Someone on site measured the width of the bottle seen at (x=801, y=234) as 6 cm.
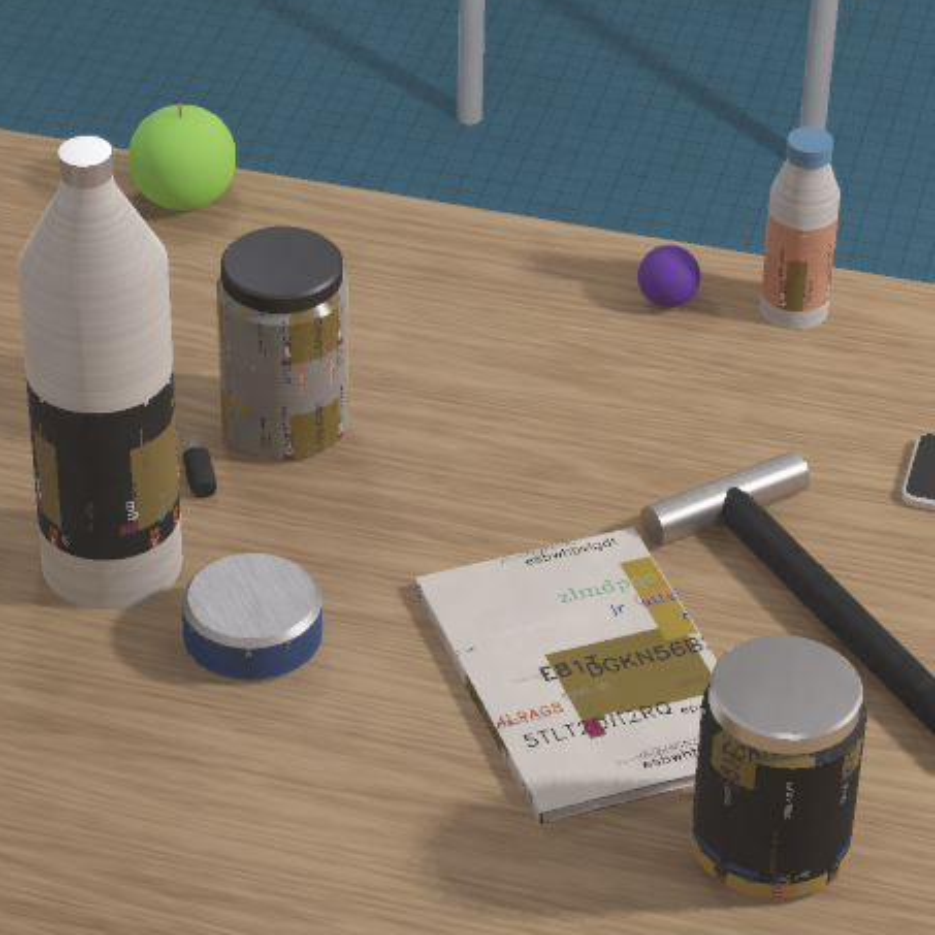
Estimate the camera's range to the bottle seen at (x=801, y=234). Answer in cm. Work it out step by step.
True size ≈ 6.0 cm (as stated)
Endpoints: (769, 225), (834, 231)
Size in pixels = √((834 − 769)² + (231 − 225)²) = 65 px
Focal length ≈ 3370 px
Depth = focal length × true size ÷ size in pixels = 3370 × 6.0 ÷ 65 = 311.1 cm
